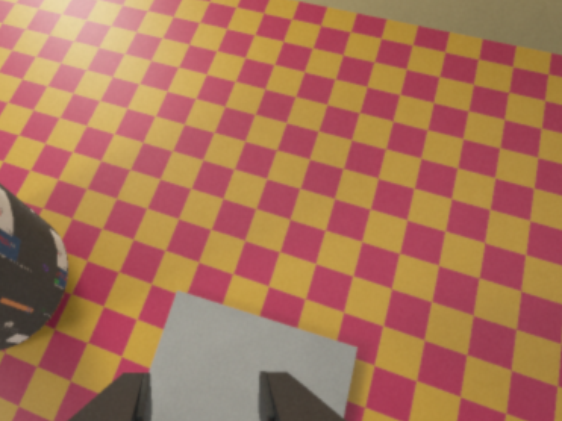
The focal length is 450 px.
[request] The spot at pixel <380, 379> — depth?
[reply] 21.6cm
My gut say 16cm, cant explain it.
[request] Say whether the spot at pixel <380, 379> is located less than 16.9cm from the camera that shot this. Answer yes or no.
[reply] no
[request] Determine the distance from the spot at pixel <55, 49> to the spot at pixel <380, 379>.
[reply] 27cm
